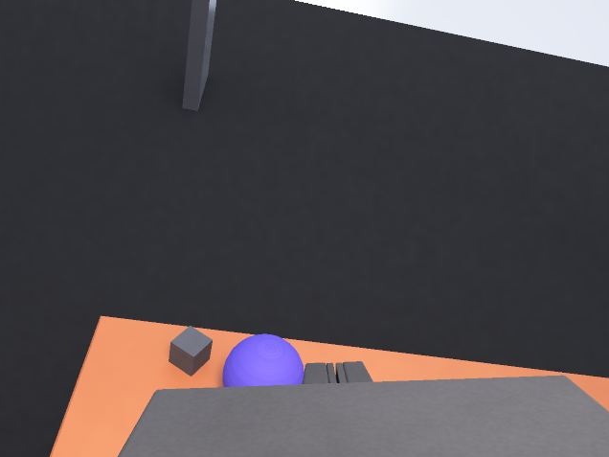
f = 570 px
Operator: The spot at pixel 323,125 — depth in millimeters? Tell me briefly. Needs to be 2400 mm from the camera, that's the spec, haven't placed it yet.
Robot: It's 2716 mm away.
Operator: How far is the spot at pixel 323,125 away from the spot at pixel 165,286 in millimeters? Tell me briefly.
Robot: roughly 1364 mm
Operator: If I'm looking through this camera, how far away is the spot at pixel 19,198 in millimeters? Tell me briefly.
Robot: The camera is 1807 mm from the spot at pixel 19,198.
